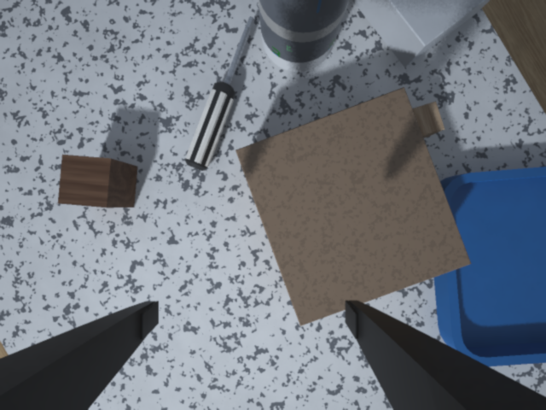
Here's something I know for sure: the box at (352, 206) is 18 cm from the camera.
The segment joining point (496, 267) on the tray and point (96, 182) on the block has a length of 34.1 cm.
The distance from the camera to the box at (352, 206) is 18 cm.
